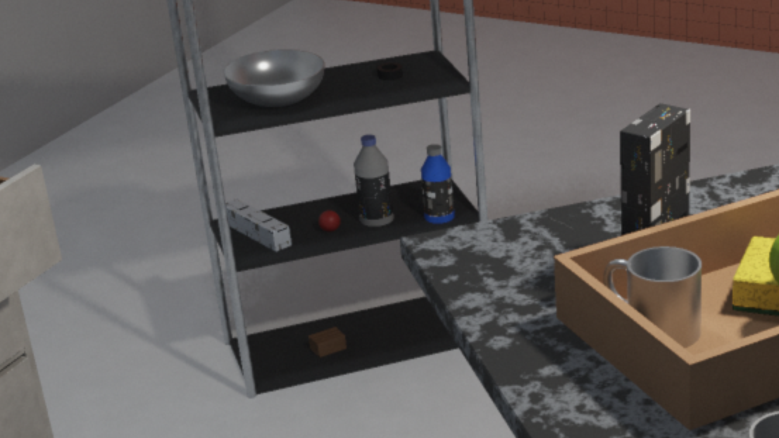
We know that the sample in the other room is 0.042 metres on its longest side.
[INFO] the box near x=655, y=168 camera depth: 1.72 metres
